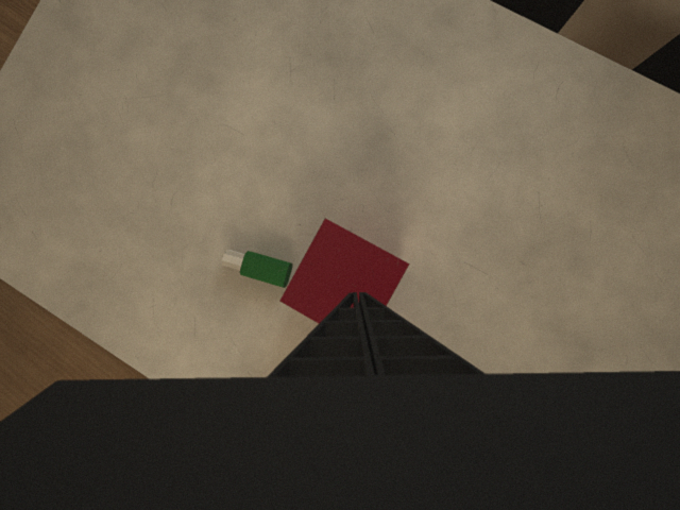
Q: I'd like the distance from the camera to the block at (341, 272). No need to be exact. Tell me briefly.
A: Close to 19 cm.
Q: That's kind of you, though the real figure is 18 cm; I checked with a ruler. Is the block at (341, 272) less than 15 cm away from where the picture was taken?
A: No.
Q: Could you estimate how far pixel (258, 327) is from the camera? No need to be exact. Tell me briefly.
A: Depth: 23 cm.
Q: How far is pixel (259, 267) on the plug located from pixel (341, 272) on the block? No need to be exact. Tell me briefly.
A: Straight line: 7 cm.
